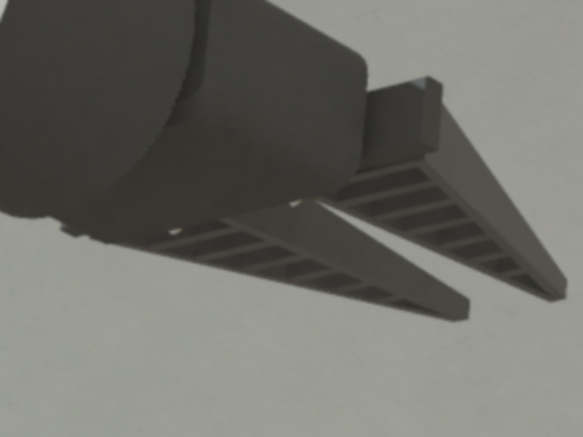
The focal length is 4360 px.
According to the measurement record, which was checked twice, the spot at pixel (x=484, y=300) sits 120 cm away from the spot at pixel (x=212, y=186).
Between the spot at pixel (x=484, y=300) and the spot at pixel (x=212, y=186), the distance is 120 cm.
